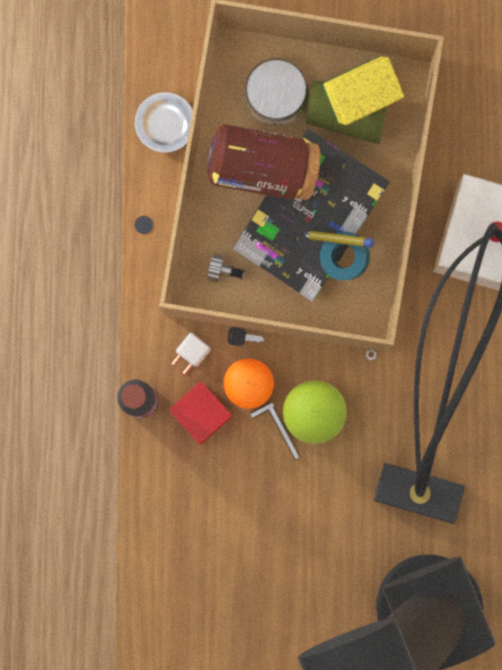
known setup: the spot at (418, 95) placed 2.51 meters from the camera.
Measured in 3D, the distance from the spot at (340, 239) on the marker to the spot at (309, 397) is 0.22 meters.
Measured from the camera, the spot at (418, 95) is 2.51 meters away.
